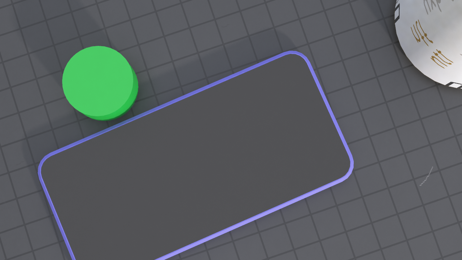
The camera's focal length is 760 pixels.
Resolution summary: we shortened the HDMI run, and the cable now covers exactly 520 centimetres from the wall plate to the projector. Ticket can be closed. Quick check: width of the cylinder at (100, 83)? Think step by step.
Depth ≈ 38.3 cm
Edge pixels: (73, 56), (127, 111)
Span in pixels = √((127 - 73)² + (111 - 56)²) = 77 px
Actual span = depth × span in pixels / focal length = 38.3 × 77 / 760 = 3.9 cm
